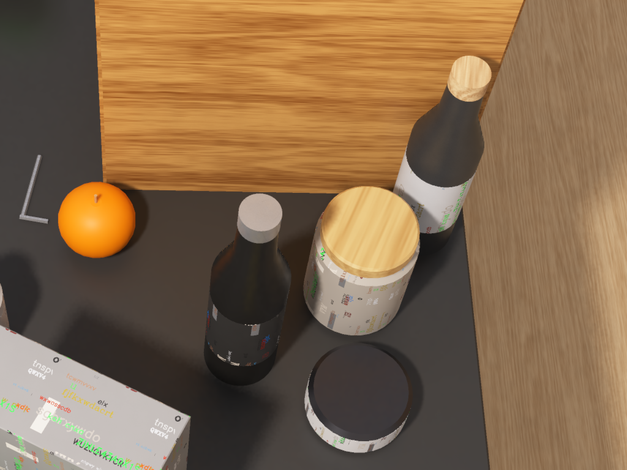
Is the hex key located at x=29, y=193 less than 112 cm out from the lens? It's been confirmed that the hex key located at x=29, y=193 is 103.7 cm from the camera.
yes
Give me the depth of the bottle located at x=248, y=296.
86.9 cm
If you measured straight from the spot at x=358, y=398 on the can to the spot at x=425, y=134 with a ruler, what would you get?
18.9 cm
